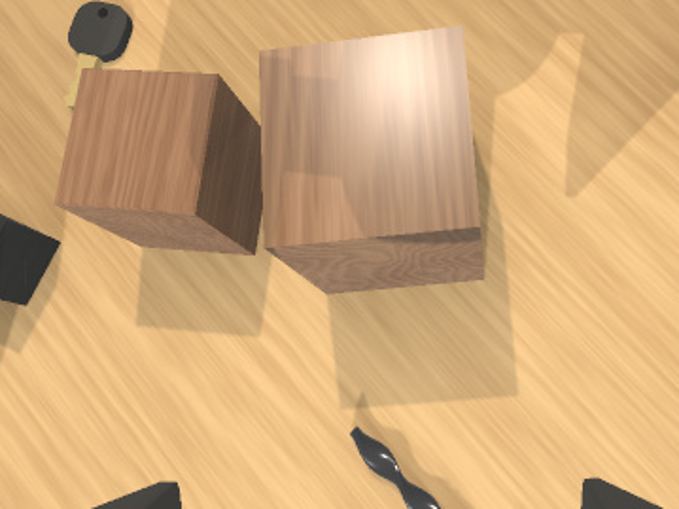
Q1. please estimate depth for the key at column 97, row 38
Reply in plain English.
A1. About 24.2 centimetres from the camera.

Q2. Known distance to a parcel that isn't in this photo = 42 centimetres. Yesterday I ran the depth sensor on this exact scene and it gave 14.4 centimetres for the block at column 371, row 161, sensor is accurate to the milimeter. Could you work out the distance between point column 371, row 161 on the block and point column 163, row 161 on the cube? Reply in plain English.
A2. 6.1 centimetres

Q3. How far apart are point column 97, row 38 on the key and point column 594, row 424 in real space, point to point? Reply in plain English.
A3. 21.8 centimetres

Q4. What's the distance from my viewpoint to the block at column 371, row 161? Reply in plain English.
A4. The depth is 14.4 centimetres.

